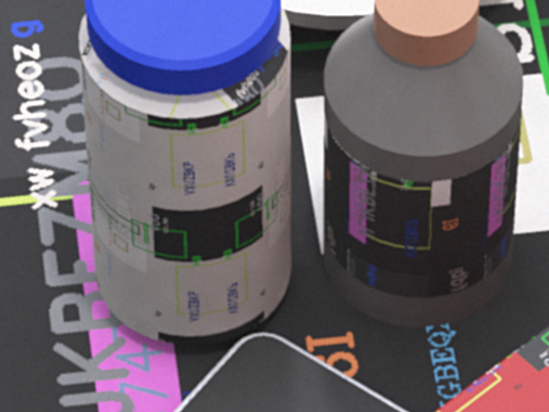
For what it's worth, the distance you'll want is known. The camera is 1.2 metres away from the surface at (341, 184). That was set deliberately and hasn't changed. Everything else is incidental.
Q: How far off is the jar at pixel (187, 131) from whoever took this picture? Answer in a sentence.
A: The depth is 1.14 metres.
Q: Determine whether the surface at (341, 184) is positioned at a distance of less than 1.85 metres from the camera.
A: yep
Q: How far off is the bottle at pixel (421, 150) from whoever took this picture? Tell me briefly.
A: 1.17 metres.
